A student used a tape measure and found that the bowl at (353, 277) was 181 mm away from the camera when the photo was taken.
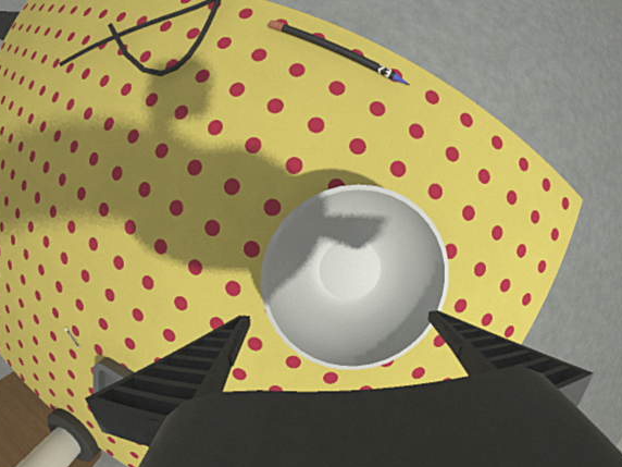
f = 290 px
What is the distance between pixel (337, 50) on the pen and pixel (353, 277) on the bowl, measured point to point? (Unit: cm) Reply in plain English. Straight line: 15 cm.
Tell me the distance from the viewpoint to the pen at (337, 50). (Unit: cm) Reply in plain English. 16.6 cm.
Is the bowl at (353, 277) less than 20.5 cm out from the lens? yes
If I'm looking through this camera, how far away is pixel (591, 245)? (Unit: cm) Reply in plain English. Depth: 93.8 cm.
